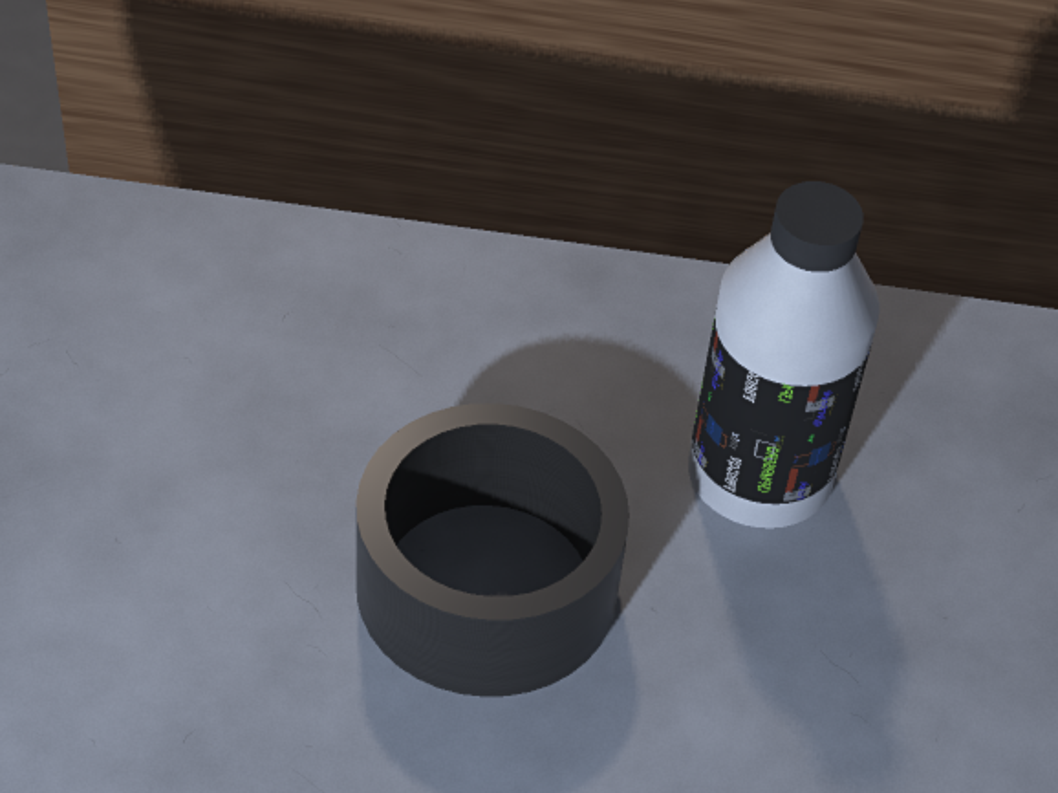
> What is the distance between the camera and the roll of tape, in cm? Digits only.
86.2
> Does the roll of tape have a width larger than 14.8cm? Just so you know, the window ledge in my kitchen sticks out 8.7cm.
No
